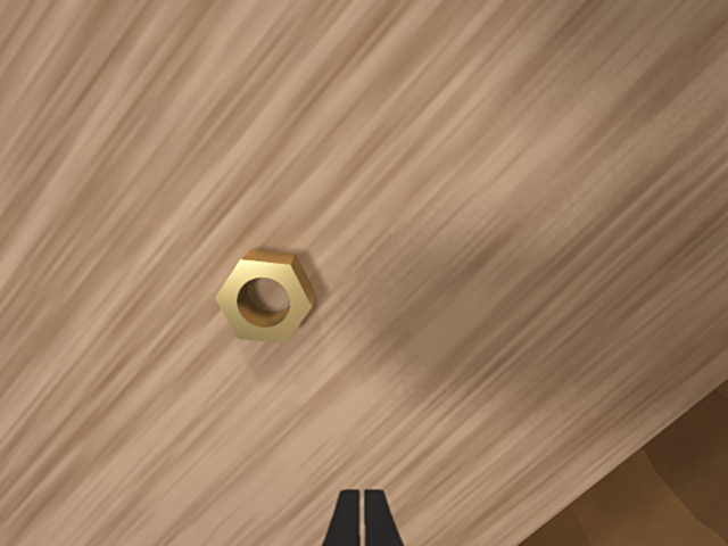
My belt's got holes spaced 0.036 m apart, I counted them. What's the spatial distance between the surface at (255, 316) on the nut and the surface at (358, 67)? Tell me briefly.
Straight line: 0.103 m.

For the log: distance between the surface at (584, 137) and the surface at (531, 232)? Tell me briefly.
Around 0.04 m, point to point.

